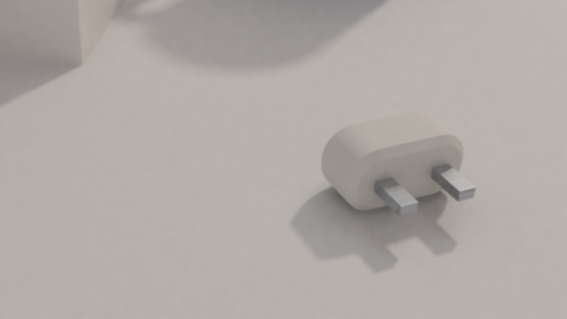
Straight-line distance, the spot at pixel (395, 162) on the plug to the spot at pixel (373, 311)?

About 2.2 inches

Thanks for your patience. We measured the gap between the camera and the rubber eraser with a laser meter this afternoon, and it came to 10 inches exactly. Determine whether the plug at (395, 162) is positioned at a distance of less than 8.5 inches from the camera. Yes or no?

No

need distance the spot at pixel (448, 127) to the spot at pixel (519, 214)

About 2.3 inches

